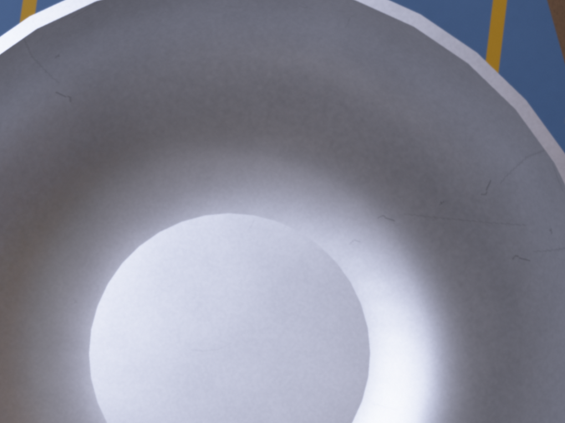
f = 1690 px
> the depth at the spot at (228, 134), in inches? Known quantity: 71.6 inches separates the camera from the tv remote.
Around 15.7 inches.
